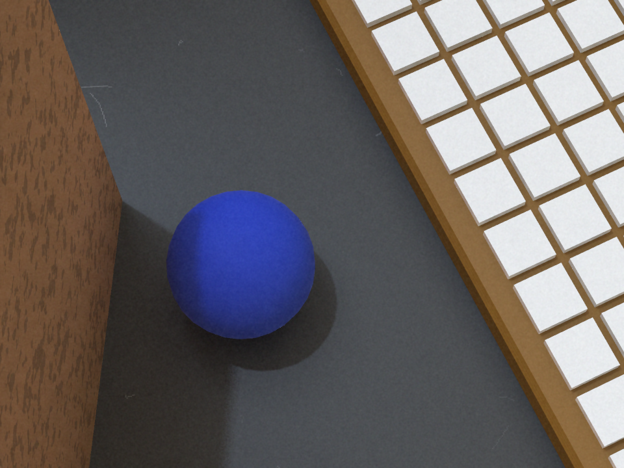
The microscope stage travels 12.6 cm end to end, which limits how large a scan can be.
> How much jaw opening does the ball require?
~4.3 cm
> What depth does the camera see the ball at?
~40.2 cm
